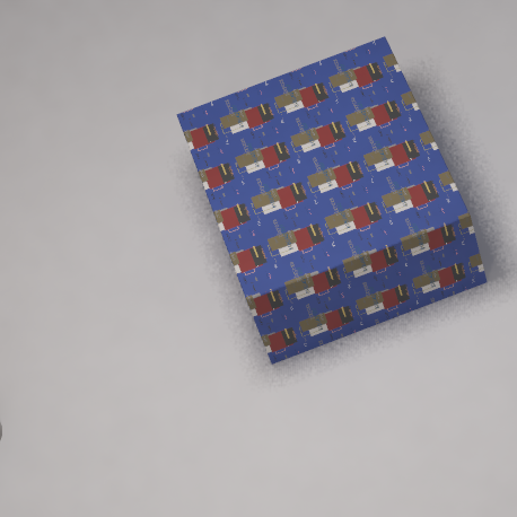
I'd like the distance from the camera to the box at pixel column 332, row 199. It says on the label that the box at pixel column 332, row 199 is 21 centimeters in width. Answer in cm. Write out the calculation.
True span ~ 21.0 cm (your figure)
Edges: (223, 239), (442, 157)
Apparent span = sqrt((442 - 223)**2 + (239 - 157)**2) = 234 px
Focal length ~ 2250 px
Depth = focal length * true span / apparent span = 2250 * 21.0 / 234 = 201.9 cm
